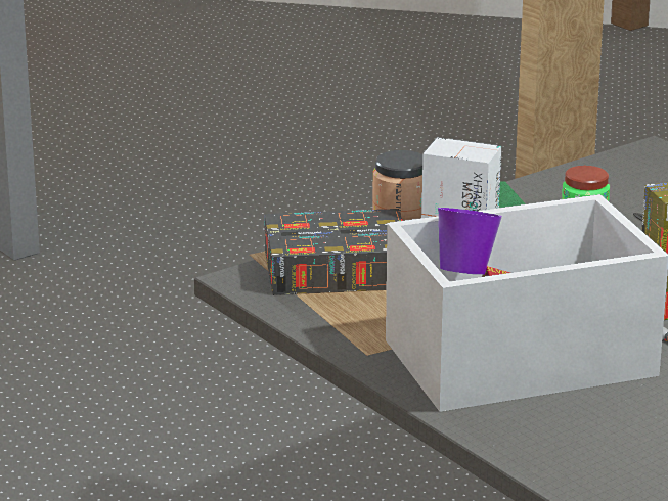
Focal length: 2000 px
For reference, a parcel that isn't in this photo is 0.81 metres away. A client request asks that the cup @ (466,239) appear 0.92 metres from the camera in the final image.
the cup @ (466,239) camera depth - 2.51 metres
